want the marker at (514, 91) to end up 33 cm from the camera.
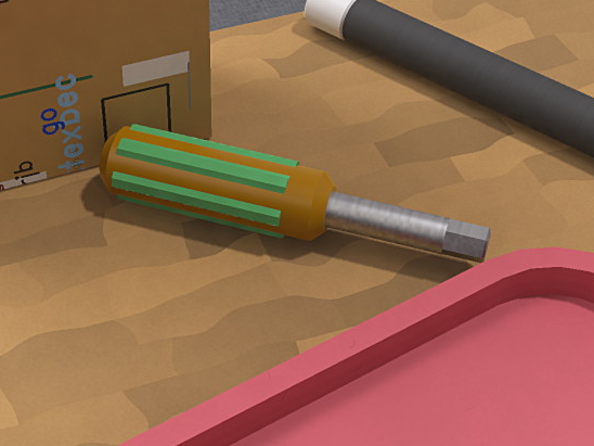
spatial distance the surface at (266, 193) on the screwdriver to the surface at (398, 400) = 6.1 cm
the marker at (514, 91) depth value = 34.4 cm
